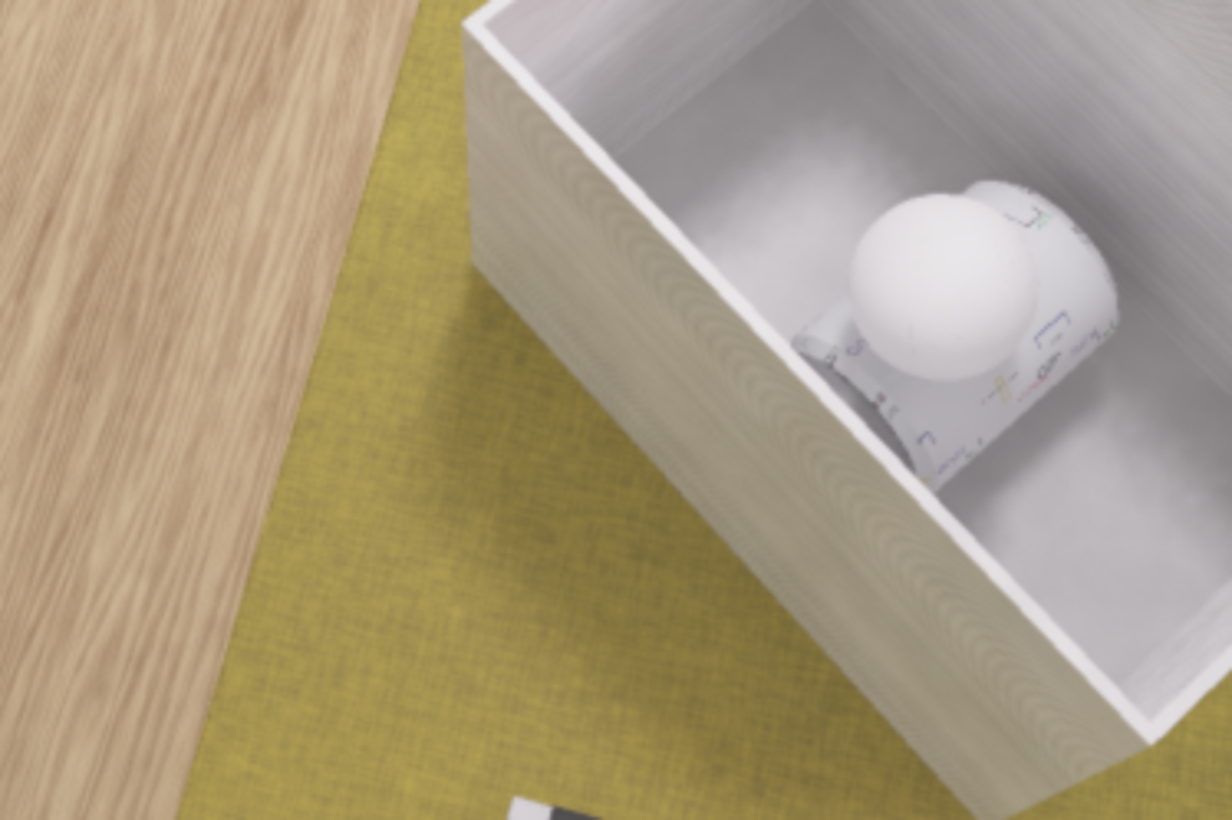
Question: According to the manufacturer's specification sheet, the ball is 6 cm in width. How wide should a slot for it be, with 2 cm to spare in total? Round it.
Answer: 8 cm

